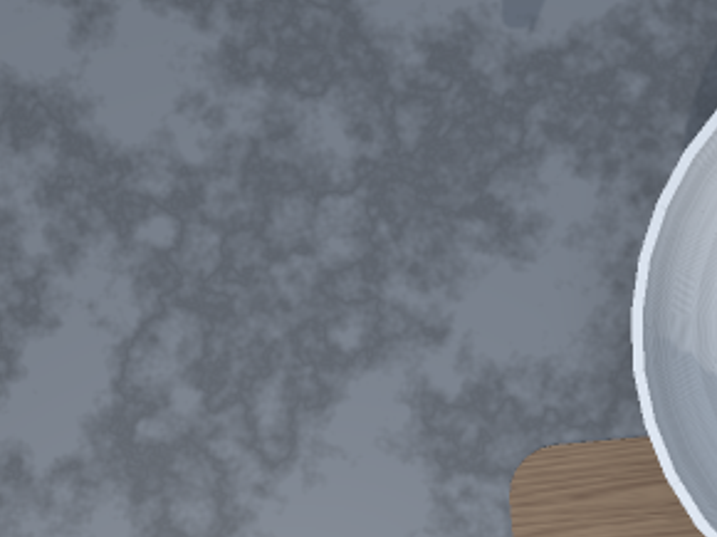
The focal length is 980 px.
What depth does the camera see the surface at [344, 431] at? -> 324 mm
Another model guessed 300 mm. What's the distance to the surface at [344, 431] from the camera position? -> 324 mm
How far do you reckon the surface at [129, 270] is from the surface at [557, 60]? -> 156 mm
